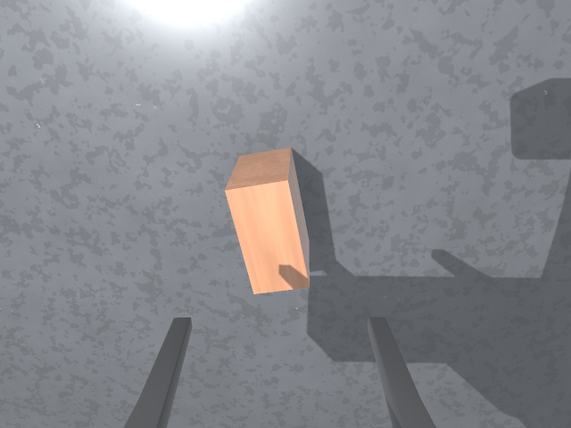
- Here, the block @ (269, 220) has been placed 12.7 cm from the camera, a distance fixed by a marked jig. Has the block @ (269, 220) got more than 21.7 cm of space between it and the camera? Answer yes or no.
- No.
